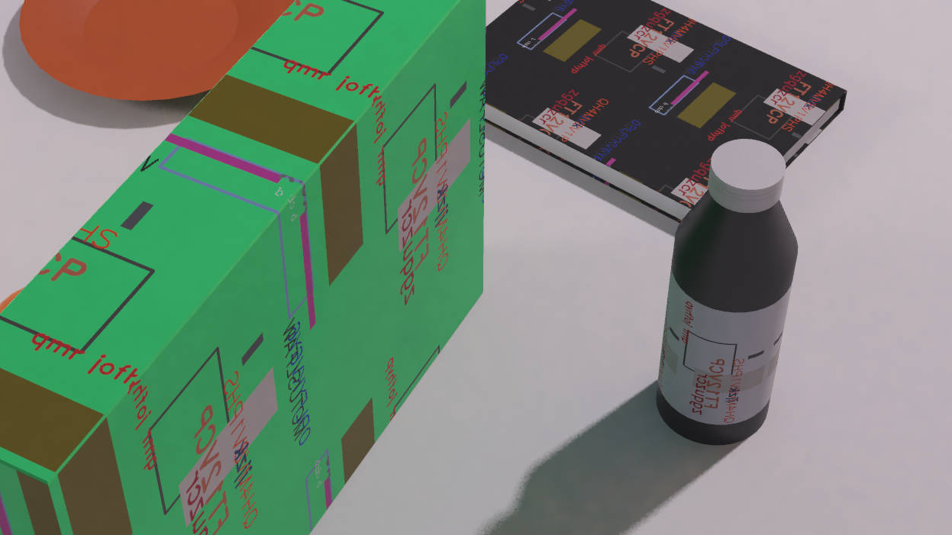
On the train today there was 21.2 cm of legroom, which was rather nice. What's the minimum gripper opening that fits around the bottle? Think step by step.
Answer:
Depth: about 78.9 cm
Edge pixels: (668, 284), (789, 299)
Apparent span = sqrt((789 - 668)^2 + (299 - 284)^2) = 122 px
Focal length: about 1860 px
True span = depth * apparent span / focal length = 78.9 * 122 / 1860 = 5.2 cm
